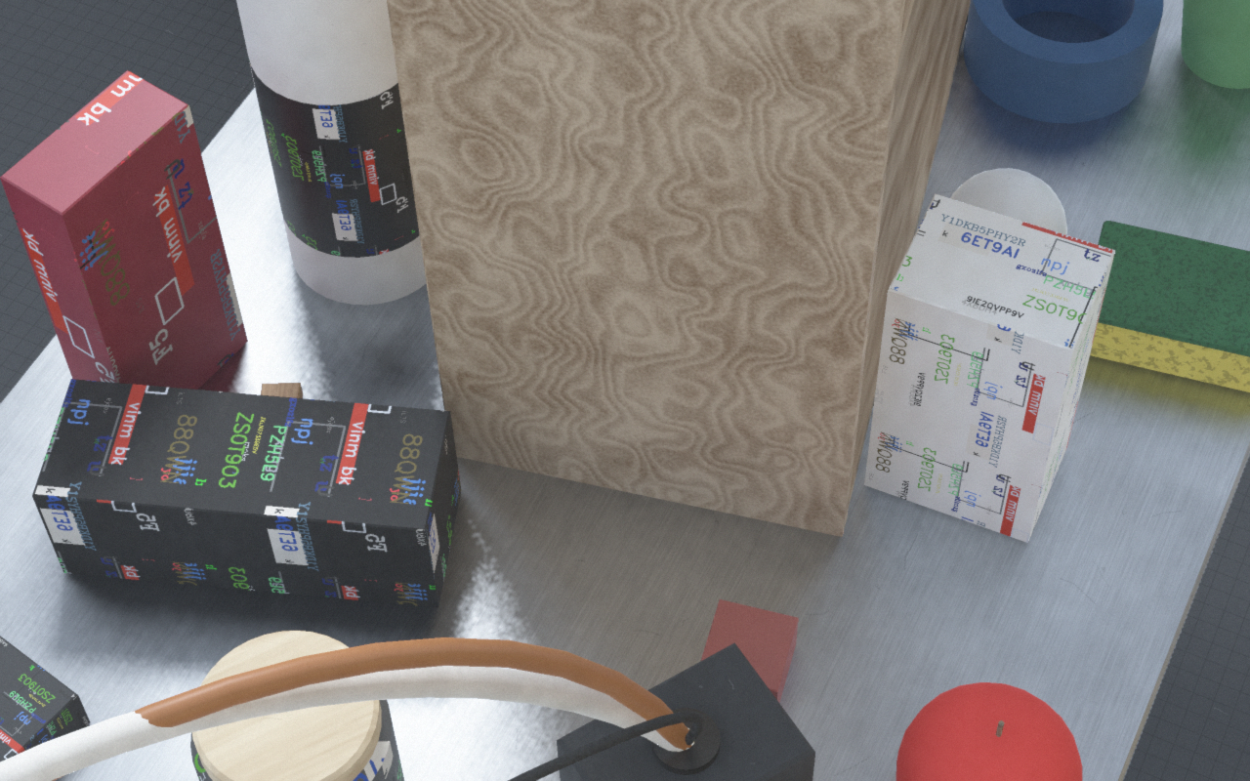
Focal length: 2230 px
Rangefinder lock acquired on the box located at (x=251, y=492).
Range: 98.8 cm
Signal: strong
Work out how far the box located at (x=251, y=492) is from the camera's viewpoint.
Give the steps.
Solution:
Distance from the camera = 98.8 cm (your figure)
So the depth is 98.8 cm.
